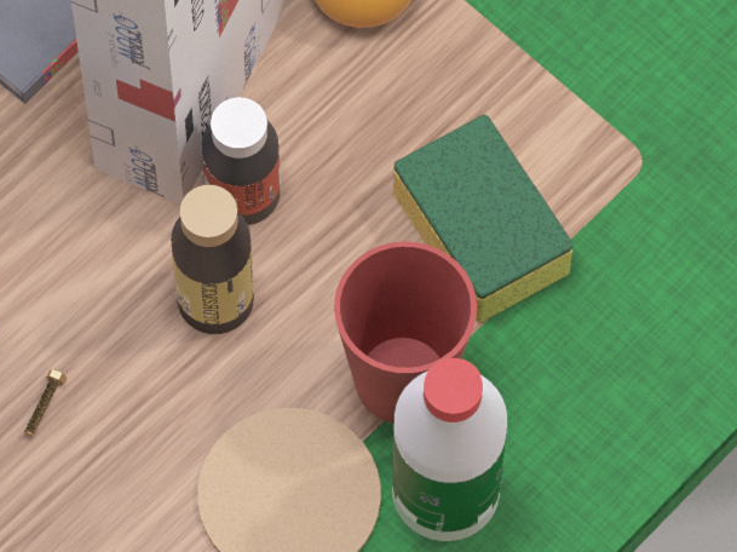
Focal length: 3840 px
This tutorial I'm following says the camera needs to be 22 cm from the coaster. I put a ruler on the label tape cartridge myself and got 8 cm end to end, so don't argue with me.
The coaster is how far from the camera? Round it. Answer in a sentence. It's 208 cm away.
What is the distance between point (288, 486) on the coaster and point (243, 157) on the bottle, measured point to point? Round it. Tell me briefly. Estimated: 18 cm.
